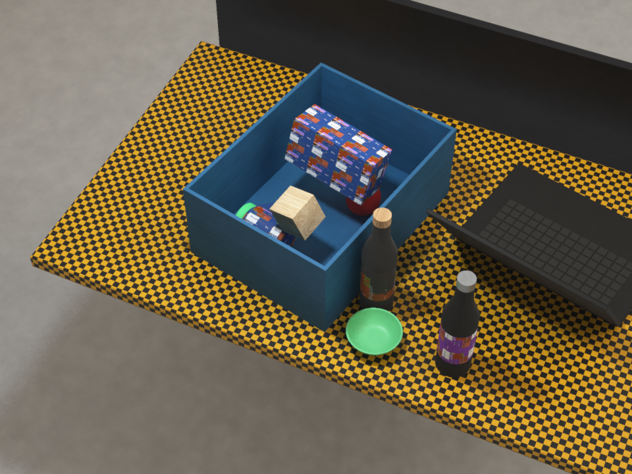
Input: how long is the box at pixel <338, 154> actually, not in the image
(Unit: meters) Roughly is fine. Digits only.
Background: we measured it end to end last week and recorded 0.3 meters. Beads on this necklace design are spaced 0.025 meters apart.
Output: 0.3
